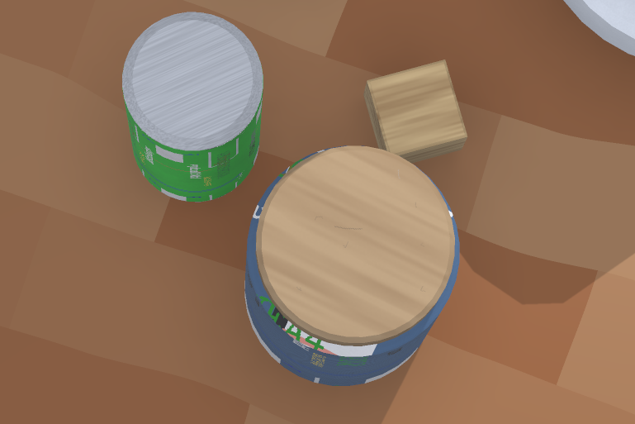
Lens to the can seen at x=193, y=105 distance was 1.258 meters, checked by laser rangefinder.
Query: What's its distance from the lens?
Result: 1.258 meters
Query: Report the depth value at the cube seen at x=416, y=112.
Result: 1.376 meters
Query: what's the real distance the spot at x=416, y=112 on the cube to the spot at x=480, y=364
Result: 0.122 meters
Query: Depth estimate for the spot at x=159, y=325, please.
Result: 1.396 meters
